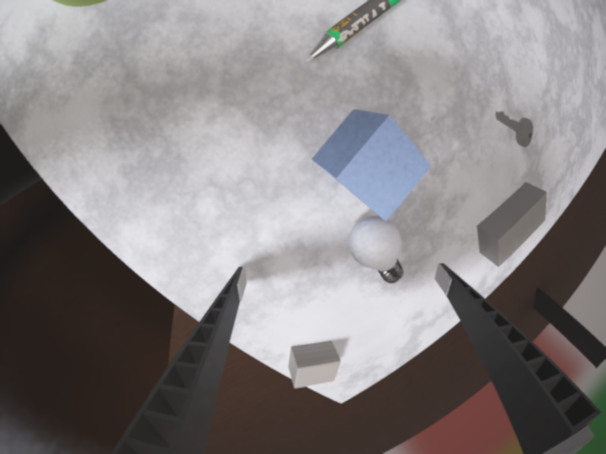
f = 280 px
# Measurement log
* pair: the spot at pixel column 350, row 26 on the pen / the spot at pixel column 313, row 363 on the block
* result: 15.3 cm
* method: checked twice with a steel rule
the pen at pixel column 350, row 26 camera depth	7.7 cm.
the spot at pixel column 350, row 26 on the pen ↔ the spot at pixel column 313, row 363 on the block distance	15.3 cm.
